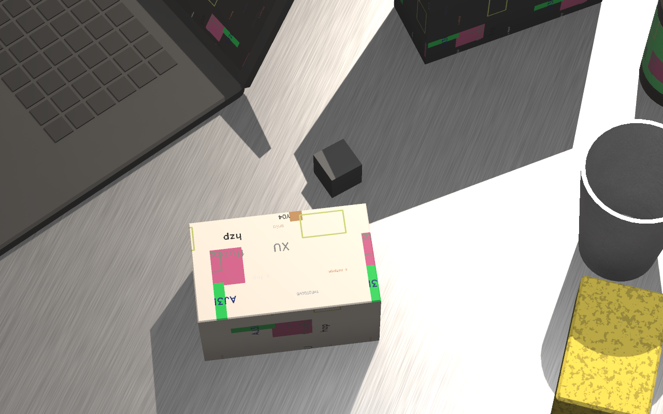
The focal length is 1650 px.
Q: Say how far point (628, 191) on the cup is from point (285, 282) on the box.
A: Close to 10.2 inches.
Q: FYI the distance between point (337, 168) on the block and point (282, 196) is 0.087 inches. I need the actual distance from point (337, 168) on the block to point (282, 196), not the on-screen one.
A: I think there's been a mix-up: it looks like 1.9 inches, not 0.087 inches.
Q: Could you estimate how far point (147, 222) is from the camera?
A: Approximately 47.3 inches.
